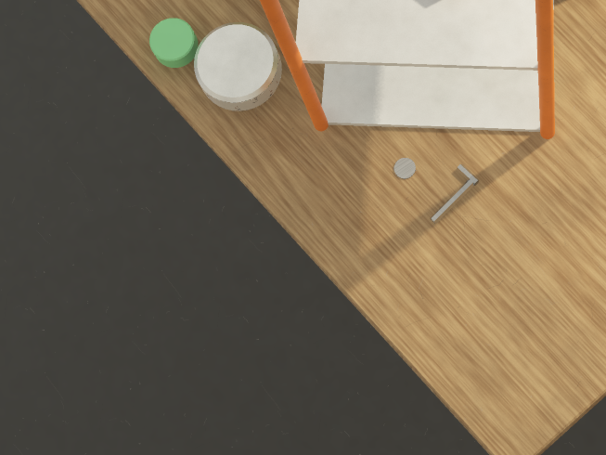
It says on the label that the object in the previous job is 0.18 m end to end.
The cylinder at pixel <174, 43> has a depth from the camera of 1.83 m.
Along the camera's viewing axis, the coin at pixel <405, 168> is 1.79 m out.
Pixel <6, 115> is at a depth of 2.67 m.
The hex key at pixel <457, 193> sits 1.77 m from the camera.
